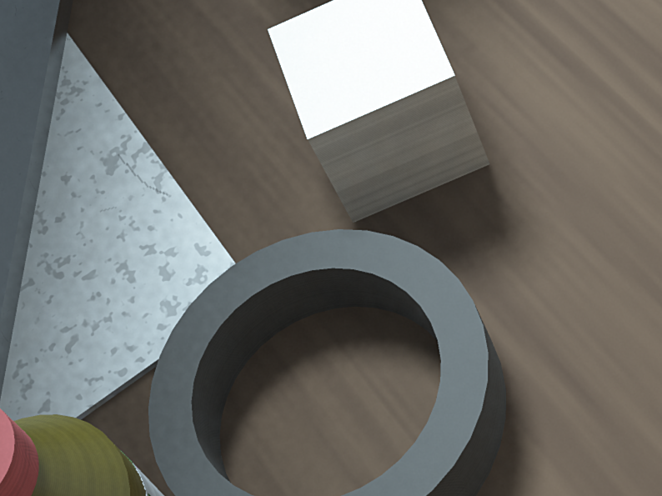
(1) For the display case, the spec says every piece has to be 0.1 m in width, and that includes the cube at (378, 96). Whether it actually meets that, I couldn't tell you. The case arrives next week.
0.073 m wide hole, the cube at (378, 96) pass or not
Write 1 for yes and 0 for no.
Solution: 1
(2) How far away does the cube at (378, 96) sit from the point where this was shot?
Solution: About 0.503 m
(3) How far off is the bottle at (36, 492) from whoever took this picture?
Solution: About 0.397 m
